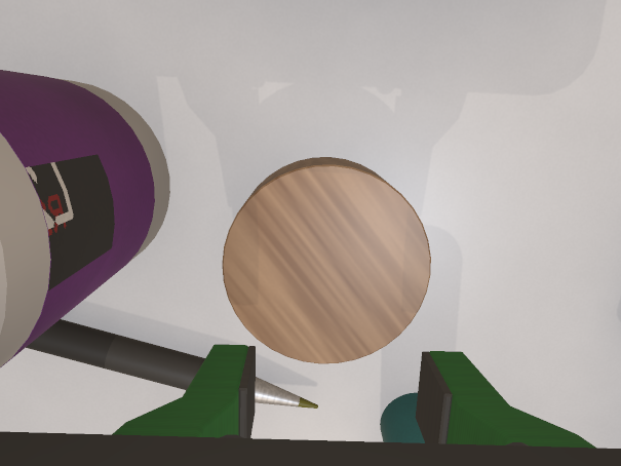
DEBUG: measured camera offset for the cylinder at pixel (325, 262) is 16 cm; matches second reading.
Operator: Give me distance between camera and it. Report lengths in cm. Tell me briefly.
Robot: The stated value is 16 cm.
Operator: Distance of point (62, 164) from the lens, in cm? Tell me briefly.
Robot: That's 10.8 cm.
